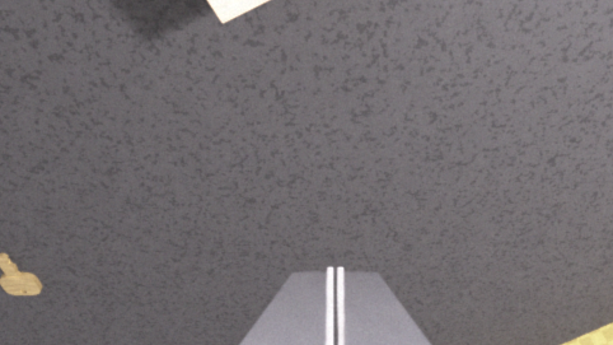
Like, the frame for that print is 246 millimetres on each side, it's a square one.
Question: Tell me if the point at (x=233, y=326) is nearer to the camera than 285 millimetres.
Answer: nope

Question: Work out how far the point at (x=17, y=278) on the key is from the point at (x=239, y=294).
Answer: 151 millimetres

